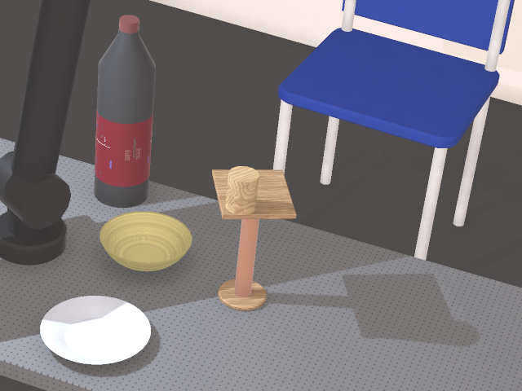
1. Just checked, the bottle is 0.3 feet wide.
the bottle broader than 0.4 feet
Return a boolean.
False
